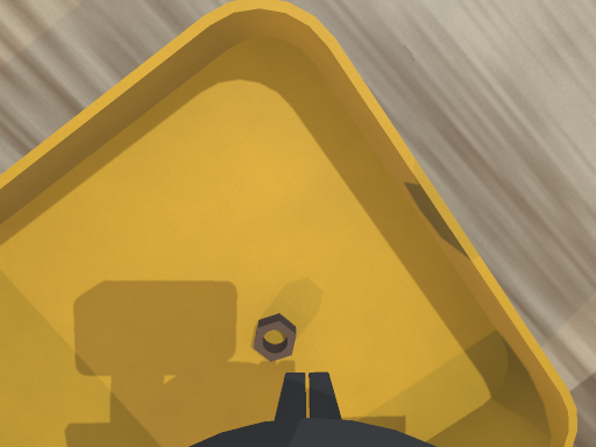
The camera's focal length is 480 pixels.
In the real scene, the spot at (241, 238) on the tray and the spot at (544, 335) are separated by 0.113 m, point to point.
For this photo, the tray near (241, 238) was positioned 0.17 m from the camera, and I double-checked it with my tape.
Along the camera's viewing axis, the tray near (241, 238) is 0.17 m out.
